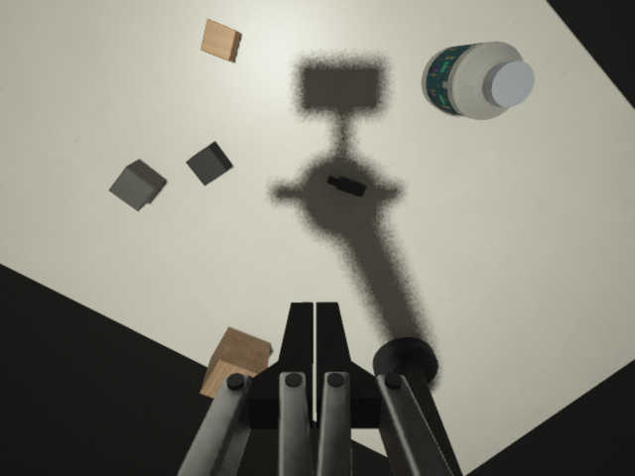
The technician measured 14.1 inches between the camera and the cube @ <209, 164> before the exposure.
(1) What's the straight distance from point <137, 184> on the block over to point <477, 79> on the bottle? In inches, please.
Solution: 12.6
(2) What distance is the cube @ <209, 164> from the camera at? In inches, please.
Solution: 14.1
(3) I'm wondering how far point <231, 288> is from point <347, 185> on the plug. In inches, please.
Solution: 7.7
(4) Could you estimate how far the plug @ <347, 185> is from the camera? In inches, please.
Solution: 15.4
